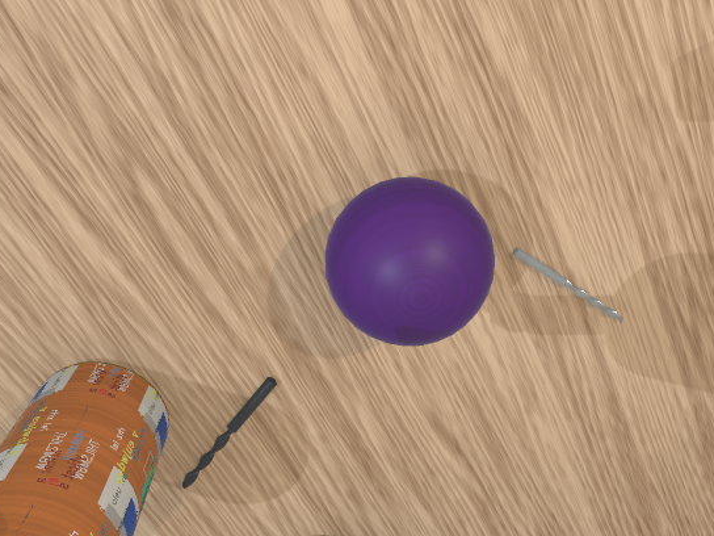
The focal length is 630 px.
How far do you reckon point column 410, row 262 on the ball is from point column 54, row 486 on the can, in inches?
6 inches
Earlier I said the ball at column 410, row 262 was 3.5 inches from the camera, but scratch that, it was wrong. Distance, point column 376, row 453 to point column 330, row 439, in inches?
1 inch
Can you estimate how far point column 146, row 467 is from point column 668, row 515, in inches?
11.5 inches
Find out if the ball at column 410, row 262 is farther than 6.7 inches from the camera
yes
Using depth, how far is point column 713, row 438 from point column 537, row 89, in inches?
8.6 inches
